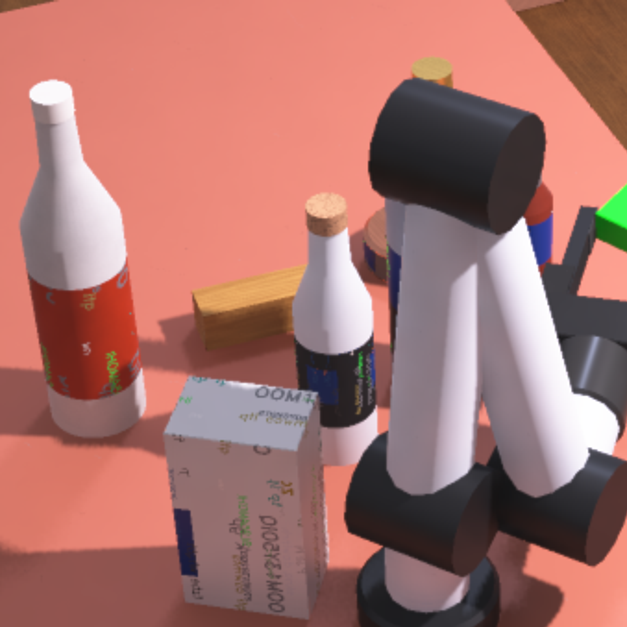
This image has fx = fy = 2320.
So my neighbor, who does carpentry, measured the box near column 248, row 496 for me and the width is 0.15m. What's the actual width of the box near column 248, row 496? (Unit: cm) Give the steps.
True span = 15.0 cm (given)
No estimate is needed, so the answer is 15.0 cm.
